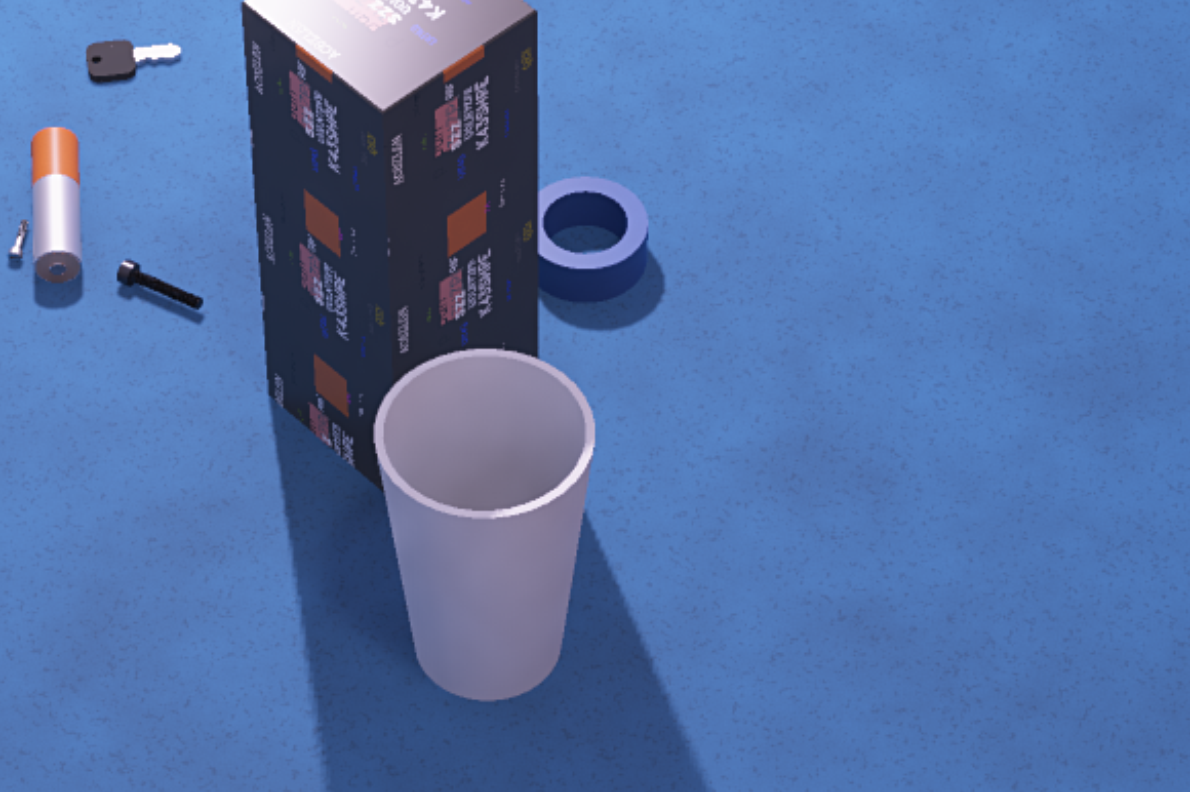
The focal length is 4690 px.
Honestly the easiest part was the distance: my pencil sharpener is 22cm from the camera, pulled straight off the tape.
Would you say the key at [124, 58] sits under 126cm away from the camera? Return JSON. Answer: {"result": false}
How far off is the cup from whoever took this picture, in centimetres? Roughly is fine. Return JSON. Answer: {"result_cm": 157}
